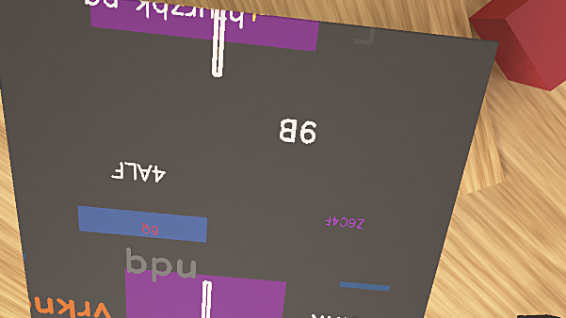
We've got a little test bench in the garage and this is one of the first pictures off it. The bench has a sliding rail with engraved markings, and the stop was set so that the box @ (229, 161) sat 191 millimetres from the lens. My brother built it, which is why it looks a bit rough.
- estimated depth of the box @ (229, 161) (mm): 191
